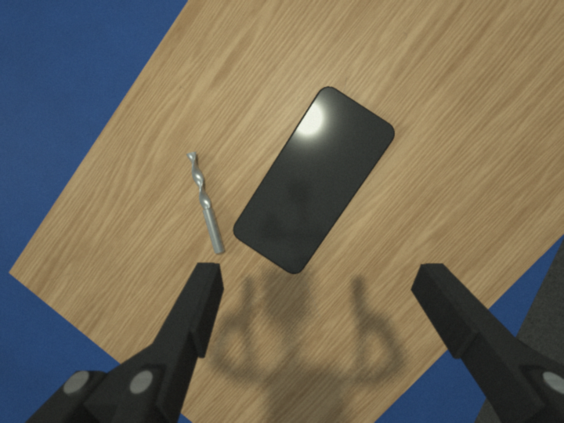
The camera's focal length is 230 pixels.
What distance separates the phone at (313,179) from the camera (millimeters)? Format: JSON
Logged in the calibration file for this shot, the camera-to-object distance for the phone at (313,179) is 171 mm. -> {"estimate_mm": 171}
